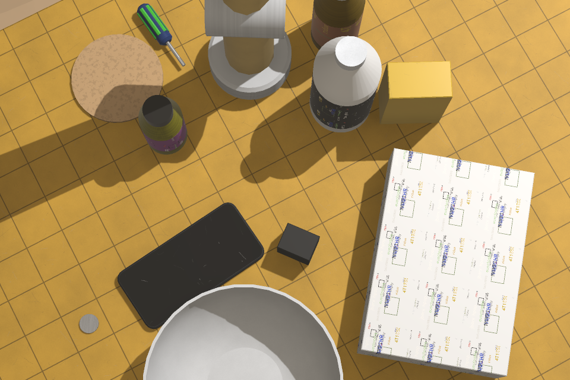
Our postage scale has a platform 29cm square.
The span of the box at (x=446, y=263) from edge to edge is 15cm.
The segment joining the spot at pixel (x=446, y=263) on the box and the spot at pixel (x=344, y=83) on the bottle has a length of 21.2cm.
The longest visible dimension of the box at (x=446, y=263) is 21.3cm.
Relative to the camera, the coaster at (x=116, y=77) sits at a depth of 121.9cm.
